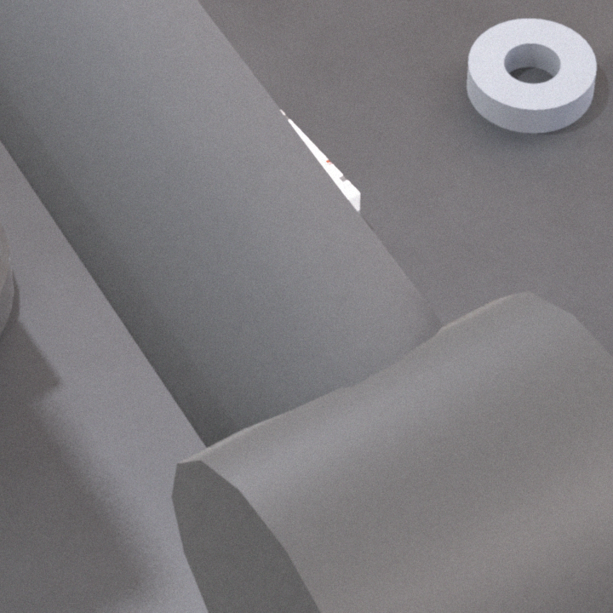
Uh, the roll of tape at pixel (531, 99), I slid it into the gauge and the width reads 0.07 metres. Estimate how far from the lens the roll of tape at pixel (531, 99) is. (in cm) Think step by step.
Physical size = 7.0 cm (as stated)
Opposite edges: (467, 70), (595, 80)
Size in pixels = √((595 − 467)² + (80 − 70)²) = 128 px
Focal length ≈ 2550 px
Distance from the camera = focal length × physical size / size in pixels = 2550 × 7.0 / 128 = 139.5 cm
